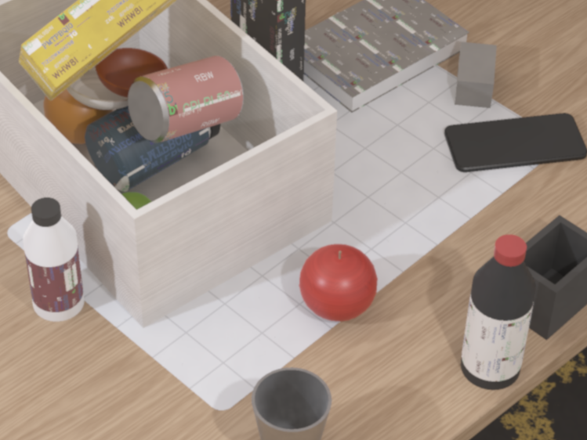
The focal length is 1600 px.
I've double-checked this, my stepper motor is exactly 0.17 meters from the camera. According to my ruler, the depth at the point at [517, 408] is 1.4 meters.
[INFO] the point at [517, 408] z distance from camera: 1.4 meters.
